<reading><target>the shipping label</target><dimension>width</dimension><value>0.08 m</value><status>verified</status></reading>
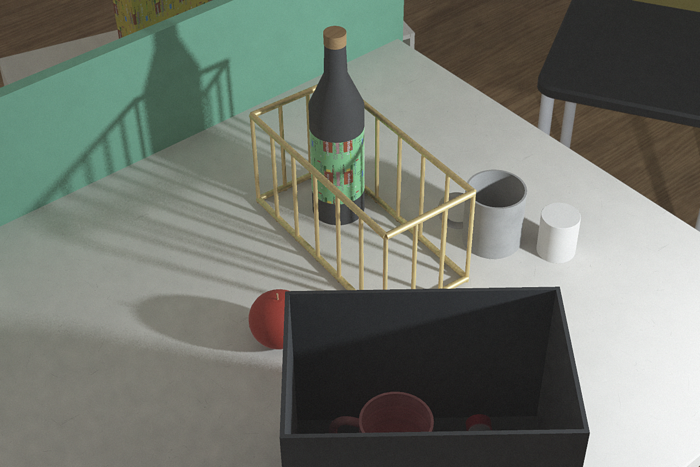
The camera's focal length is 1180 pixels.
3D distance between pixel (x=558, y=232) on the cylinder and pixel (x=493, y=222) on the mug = 0.09 m
